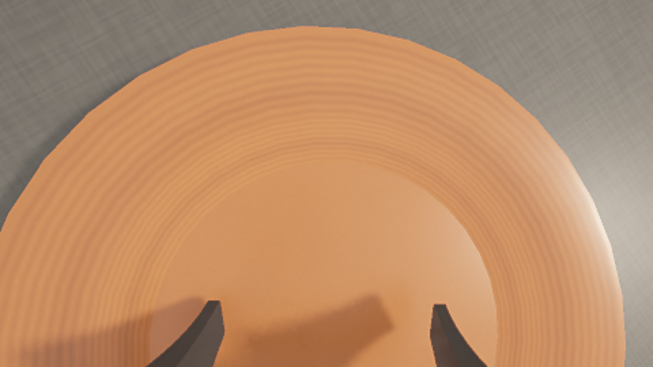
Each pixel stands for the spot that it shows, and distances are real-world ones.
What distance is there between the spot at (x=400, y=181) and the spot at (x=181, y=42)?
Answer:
~109 mm
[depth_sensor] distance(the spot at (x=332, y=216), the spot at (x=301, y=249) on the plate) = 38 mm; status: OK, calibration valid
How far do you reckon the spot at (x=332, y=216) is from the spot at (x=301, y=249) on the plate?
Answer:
38 mm
